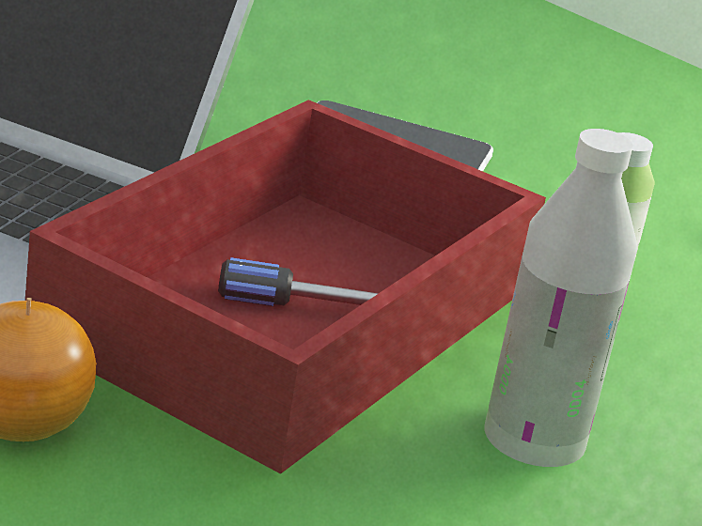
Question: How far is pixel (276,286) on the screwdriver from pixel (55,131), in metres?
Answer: 0.251

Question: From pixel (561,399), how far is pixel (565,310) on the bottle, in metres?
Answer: 0.06

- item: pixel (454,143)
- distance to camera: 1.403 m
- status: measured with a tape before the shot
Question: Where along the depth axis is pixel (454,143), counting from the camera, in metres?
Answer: 1.403

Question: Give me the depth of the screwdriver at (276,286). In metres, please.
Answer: 1.133

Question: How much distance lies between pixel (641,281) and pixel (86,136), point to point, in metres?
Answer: 0.42

